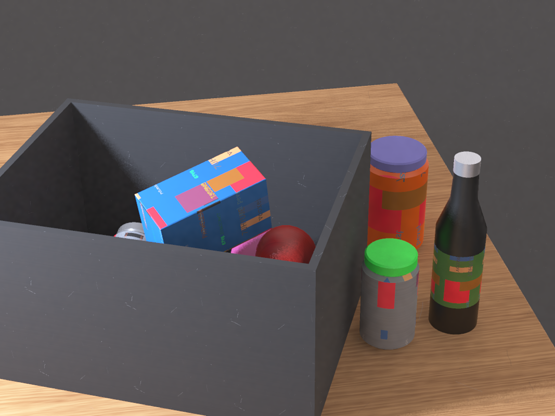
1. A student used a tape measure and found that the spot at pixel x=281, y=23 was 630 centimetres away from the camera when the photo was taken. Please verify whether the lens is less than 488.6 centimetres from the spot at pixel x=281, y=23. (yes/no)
No
